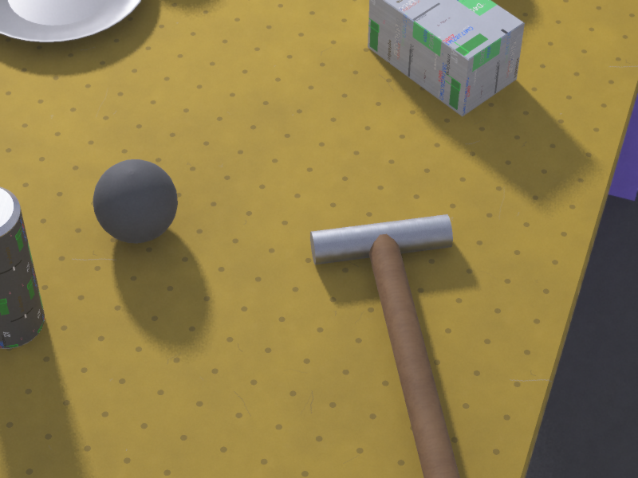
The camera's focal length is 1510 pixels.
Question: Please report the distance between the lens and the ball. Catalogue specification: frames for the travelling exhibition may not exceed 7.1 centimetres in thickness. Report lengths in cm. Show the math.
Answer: Physical span: about 6.5 cm
Endpoints: (93, 201), (177, 201)
Span in the image = 177 - 93 = 84 px
Depth = focal length * physical span / span in the image = 1510 * 6.5 / 84 = 116.8 cm
